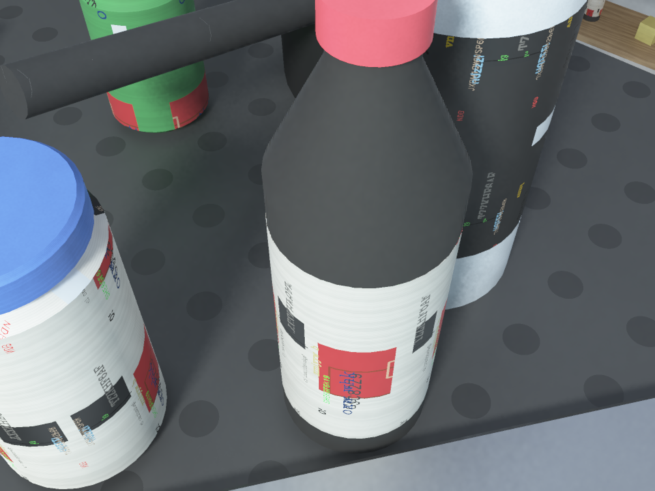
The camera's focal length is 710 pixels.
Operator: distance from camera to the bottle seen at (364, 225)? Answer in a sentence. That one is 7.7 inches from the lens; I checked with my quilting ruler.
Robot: No need to estimate: it's 7.7 inches.
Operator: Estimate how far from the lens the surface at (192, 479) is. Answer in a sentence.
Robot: That's 11.7 inches.
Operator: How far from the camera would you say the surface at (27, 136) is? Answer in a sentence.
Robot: The camera is 17.1 inches from the surface at (27, 136).
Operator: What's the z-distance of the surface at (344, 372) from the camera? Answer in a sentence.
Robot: The camera is 9.9 inches from the surface at (344, 372).
